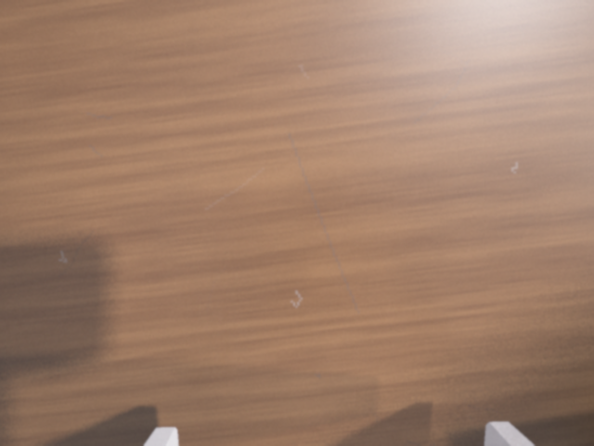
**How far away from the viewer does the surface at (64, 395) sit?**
13.9 cm

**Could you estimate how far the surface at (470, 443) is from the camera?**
14.5 cm

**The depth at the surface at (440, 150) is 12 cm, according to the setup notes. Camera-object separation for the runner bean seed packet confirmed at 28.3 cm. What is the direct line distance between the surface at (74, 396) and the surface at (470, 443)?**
12.7 cm

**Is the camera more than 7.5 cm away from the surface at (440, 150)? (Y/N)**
Y

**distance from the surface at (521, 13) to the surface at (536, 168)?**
4.1 cm

